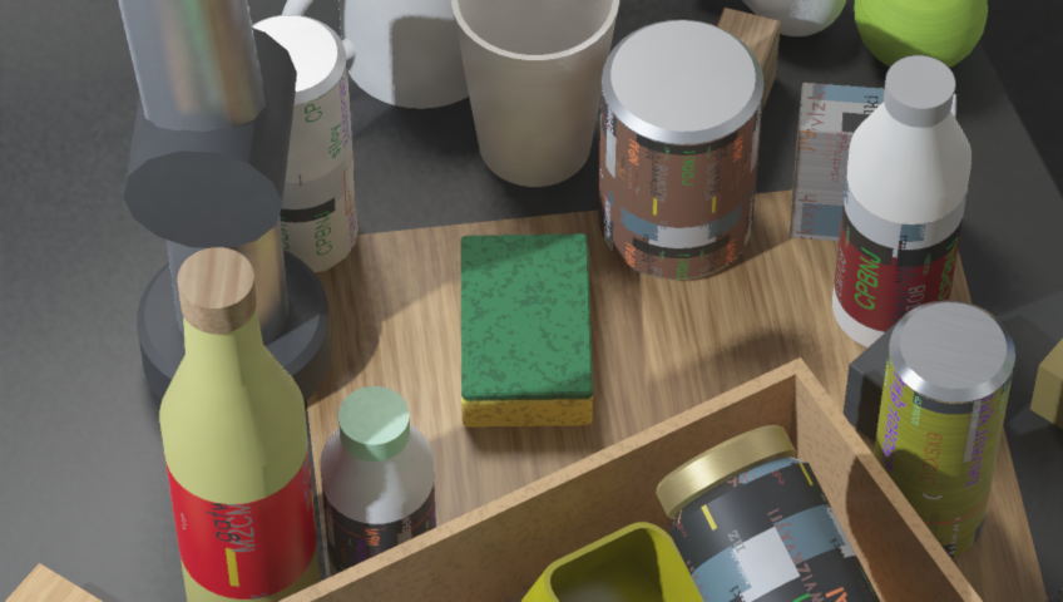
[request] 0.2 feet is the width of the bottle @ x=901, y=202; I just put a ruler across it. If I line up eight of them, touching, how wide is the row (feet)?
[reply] 1.6 feet.
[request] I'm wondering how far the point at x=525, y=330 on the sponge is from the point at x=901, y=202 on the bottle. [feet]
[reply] 0.7 feet.
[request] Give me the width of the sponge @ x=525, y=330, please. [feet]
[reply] 0.2 feet.
